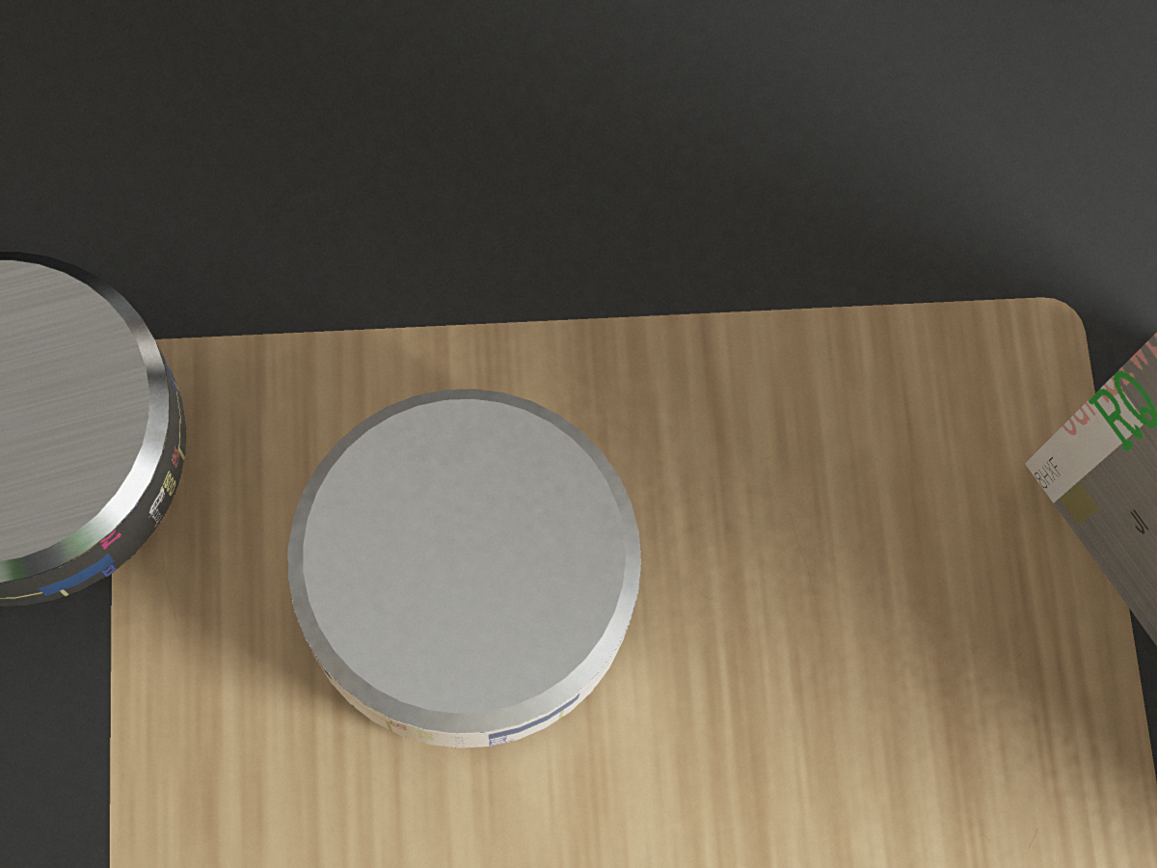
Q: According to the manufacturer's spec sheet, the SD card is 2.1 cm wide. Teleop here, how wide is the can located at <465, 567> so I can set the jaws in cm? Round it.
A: approx. 8 cm
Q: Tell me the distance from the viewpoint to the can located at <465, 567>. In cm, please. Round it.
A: approx. 43 cm
